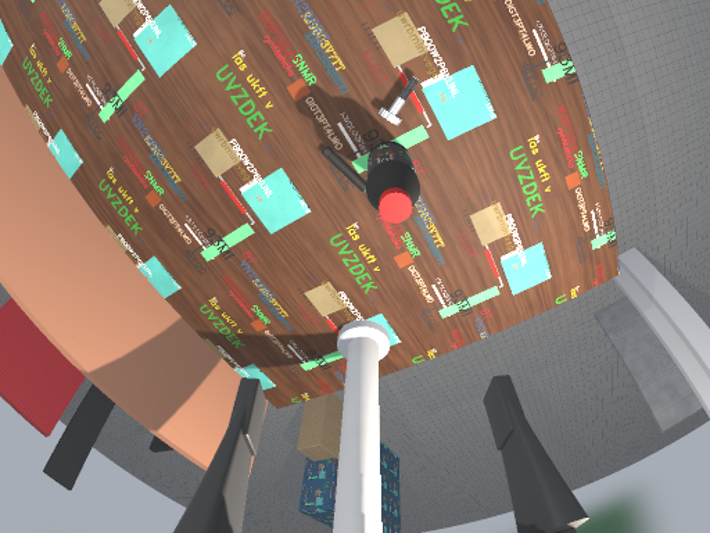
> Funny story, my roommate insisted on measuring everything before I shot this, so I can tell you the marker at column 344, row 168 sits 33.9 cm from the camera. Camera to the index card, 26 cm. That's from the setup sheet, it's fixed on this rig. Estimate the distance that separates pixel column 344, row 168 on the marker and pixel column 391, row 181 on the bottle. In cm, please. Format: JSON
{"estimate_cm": 9.8}
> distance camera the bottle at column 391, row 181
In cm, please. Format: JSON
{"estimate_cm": 25.4}
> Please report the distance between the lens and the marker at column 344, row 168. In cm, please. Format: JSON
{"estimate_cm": 33.9}
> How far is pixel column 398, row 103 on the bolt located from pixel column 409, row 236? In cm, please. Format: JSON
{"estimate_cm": 14.4}
